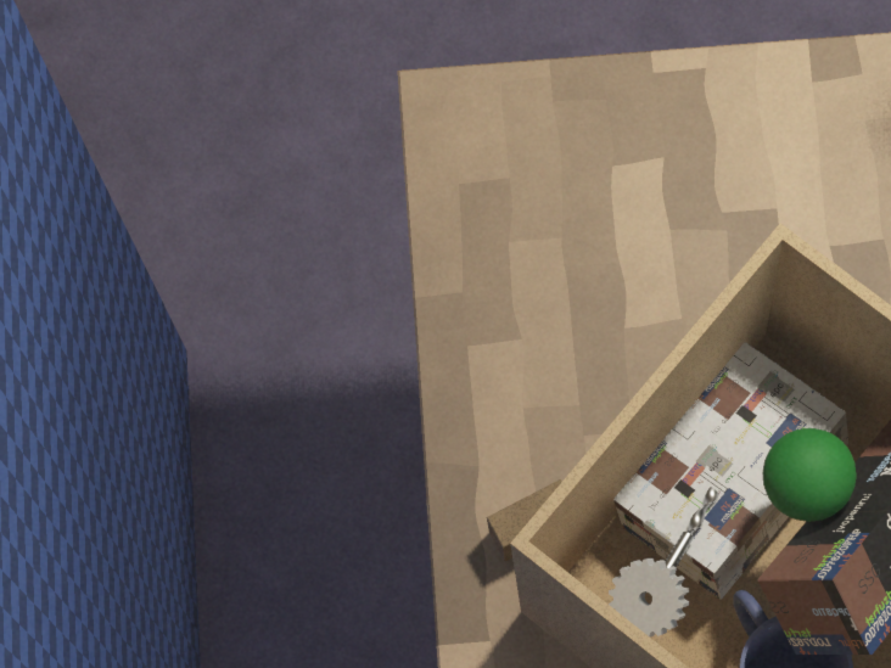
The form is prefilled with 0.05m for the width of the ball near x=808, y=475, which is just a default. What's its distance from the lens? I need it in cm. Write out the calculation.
Real span ≈ 6.5 cm
Opposite edges: (776, 441), (841, 507)
Apparent span = √((841 − 776)² + (507 − 441)²) = 93 px
Focal length ≈ 2700 px
Distance = focal length × real span ÷ apparent span = 2700 × 6.5 ÷ 93 = 188.7 cm
